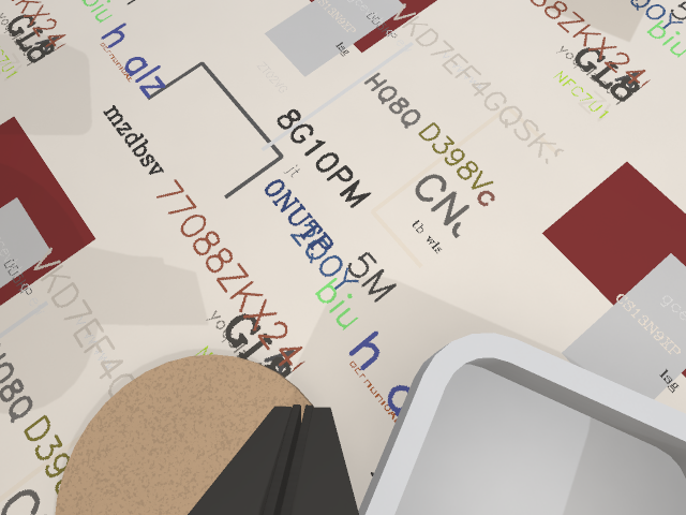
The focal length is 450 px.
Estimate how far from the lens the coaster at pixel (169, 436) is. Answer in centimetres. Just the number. 17.2
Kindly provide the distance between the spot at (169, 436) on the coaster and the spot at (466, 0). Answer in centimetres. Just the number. 24
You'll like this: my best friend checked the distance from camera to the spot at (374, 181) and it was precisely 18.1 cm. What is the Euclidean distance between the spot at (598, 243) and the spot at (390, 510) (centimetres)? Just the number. 12.2
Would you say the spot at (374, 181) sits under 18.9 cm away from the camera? yes
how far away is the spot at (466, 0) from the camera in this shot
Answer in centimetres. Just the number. 20.3
